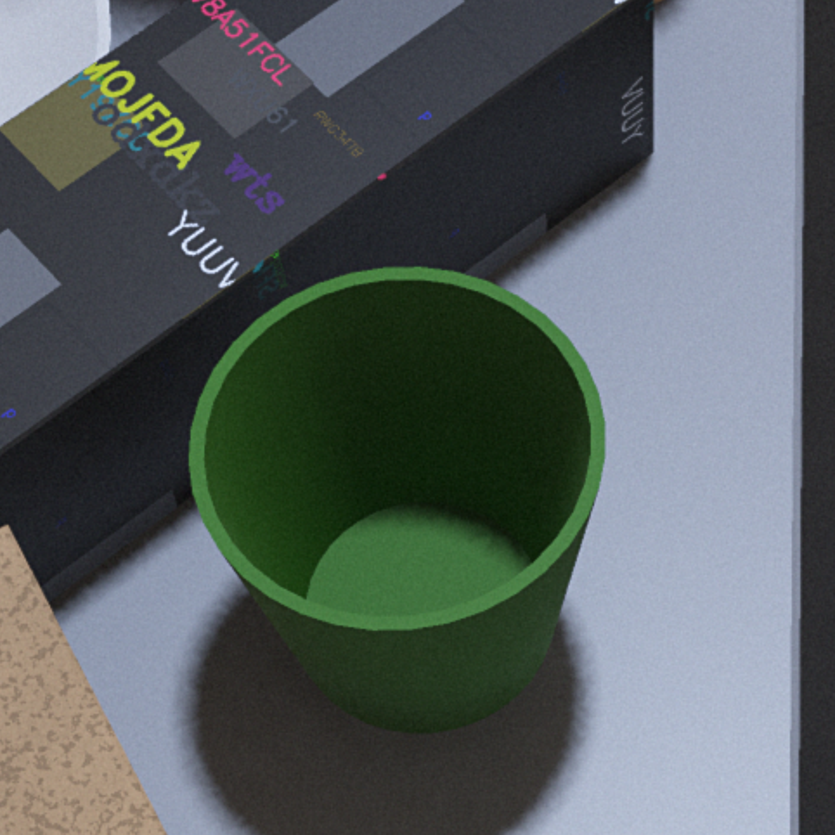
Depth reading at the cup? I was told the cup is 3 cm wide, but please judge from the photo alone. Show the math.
Actual span: about 8.2 cm
Edges: (257, 600), (586, 366)
Span in pixels = sqrt((586 - 257)^2 + (600 - 366)^2) = 404 px
Focal length: about 2860 px
Depth = focal length * actual span / span in pixels = 2860 * 8.2 / 404 = 58.0 cm
